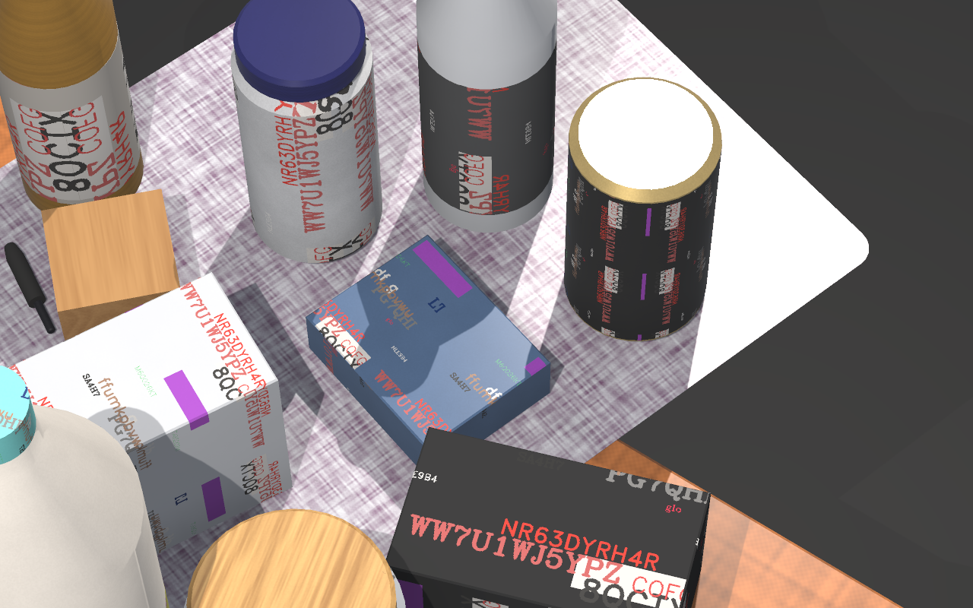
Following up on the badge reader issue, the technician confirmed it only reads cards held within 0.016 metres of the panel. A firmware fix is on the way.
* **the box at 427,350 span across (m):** 0.09
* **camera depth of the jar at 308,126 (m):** 1.23
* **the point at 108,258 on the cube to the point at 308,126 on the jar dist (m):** 0.11
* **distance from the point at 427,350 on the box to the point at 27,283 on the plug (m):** 0.19
